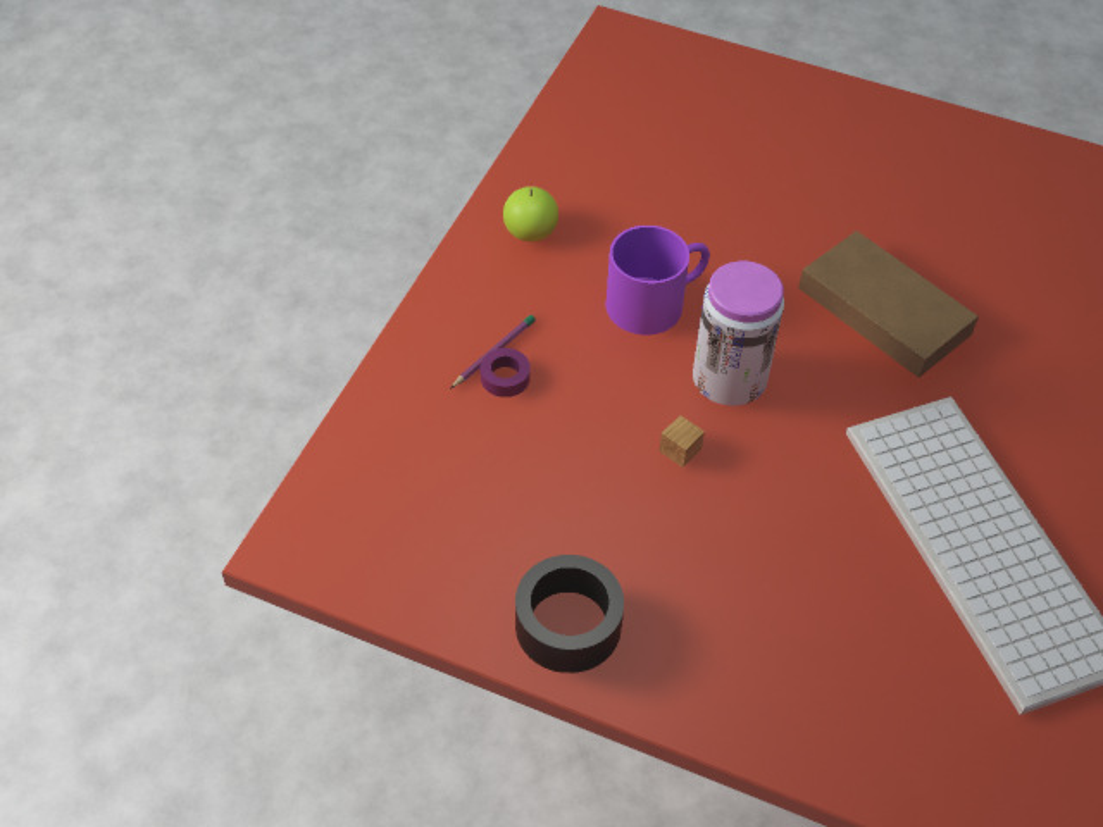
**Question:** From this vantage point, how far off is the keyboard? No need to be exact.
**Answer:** The camera is 1.5 m from the keyboard.

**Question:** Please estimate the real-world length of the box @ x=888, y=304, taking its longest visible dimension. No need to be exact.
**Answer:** Around 0.2 m, longest side.

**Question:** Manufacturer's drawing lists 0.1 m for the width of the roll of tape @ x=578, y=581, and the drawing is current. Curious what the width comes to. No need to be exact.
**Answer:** I'll go with the given 0.1 m.

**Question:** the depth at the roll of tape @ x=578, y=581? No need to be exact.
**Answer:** It's 1.4 m away.

